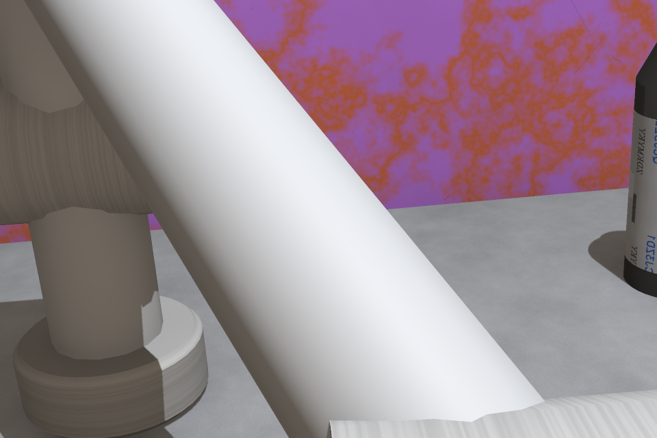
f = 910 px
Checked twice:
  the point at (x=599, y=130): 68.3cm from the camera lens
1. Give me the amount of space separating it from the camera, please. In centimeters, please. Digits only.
68.3
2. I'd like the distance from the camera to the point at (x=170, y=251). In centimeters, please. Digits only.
64.1
